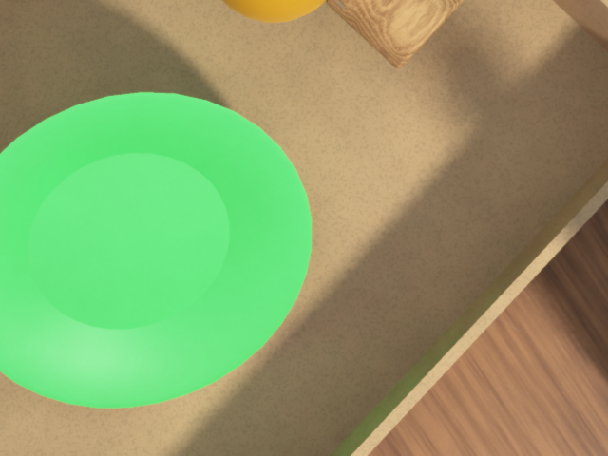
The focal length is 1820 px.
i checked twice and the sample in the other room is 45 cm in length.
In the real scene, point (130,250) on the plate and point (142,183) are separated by 3.5 cm, point to point.
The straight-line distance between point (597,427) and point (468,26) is 20.4 cm.
